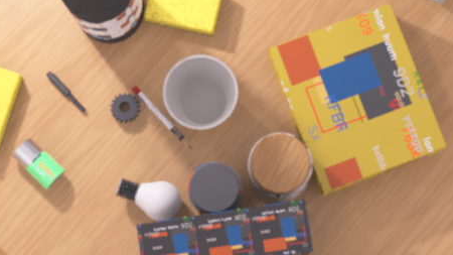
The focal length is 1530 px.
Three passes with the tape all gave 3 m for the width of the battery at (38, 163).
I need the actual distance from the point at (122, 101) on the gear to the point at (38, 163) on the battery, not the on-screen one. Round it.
I get 13cm.
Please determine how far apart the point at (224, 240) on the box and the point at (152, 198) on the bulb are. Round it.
Around 28cm.
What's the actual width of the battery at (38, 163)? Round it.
3 m can't be right. It looks like about 3cm.
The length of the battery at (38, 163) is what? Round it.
My estimate is 6cm.
